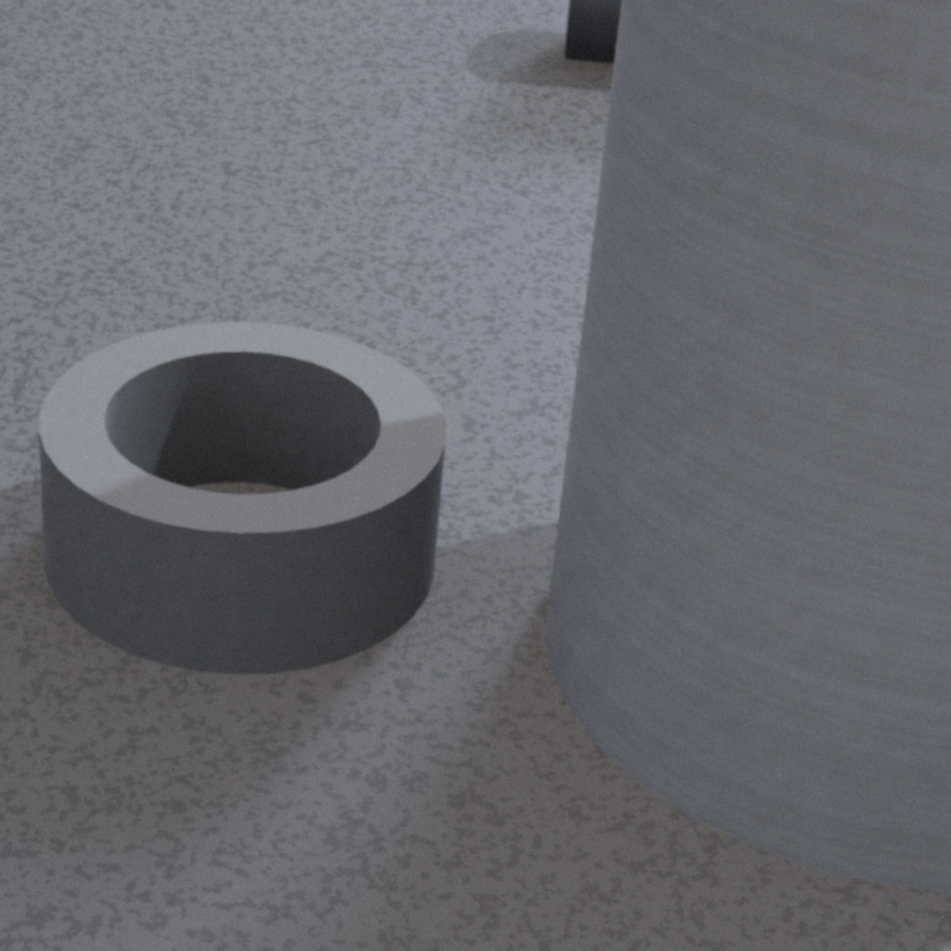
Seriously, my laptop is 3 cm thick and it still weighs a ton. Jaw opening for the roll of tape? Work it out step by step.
Distance ≈ 24.0 cm
Edges: (42, 498), (440, 498)
Size in pixels = 440 − 42 = 398 px
Focal length ≈ 2120 px
Actual size = distance × size in pixels ÷ focal length = 24.0 × 398 ÷ 2120 = 4.5 cm
